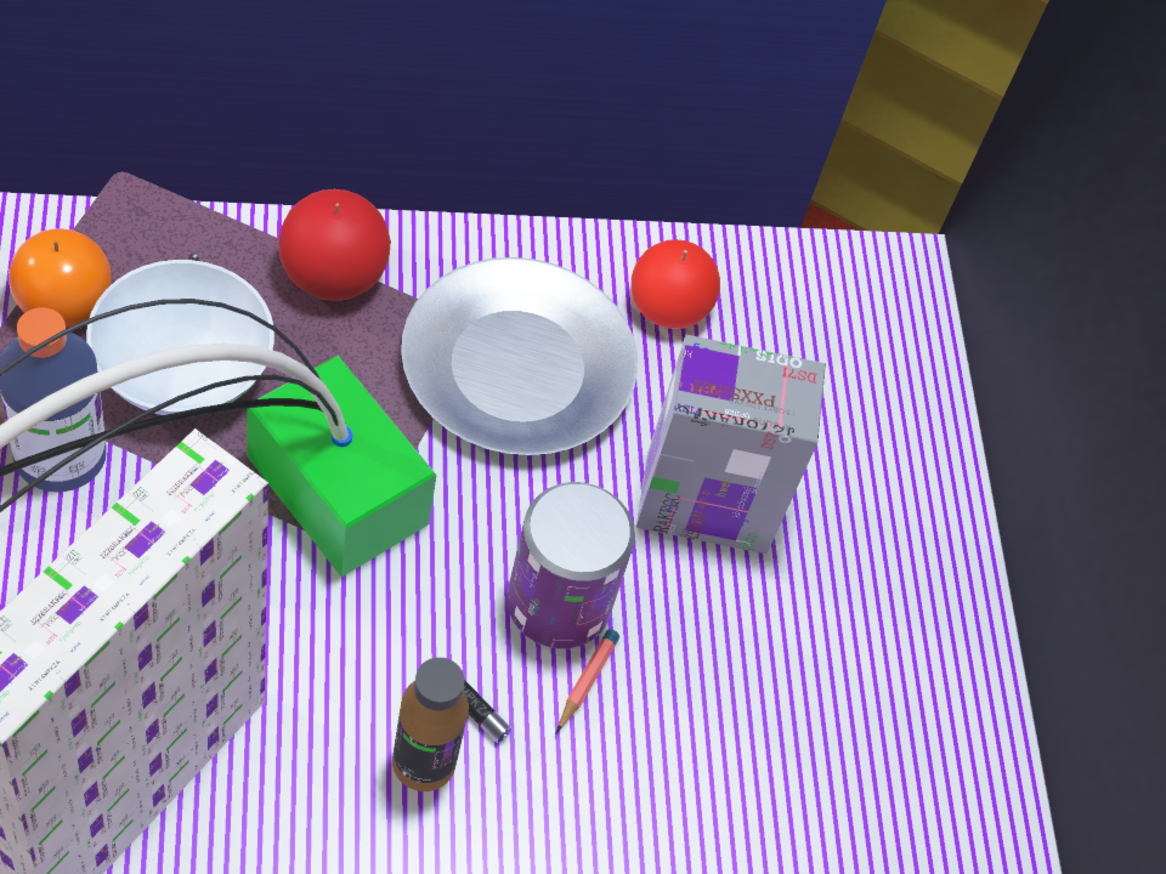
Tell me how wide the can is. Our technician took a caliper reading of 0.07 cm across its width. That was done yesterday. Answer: 0.07 cm can't be right. It looks like about 0.07 meters.
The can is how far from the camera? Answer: 1.31 meters
